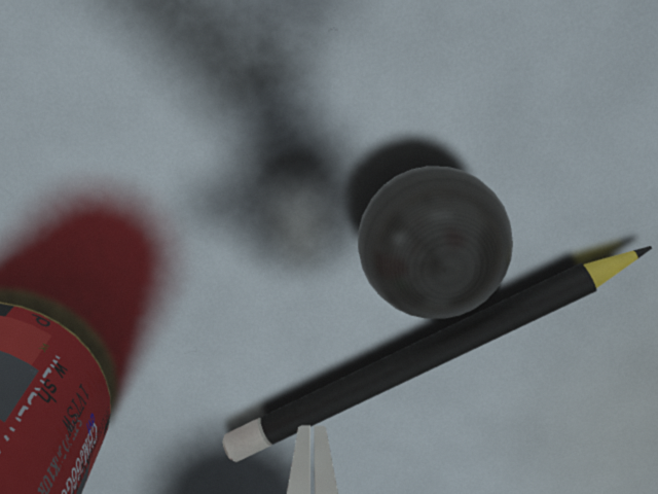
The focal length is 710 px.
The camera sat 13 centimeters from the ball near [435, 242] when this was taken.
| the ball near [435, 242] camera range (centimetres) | 13 |
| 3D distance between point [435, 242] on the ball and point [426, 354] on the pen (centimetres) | 4.3 |
